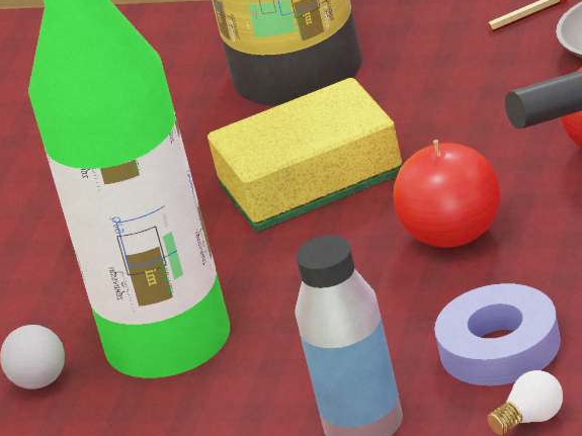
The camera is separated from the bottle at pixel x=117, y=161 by 1.69 metres.
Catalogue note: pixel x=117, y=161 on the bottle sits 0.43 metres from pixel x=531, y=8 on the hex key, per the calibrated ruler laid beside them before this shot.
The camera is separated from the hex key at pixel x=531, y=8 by 2.02 metres.
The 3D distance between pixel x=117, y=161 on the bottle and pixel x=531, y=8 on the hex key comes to 0.43 metres.
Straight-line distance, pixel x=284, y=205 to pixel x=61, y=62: 0.25 metres.
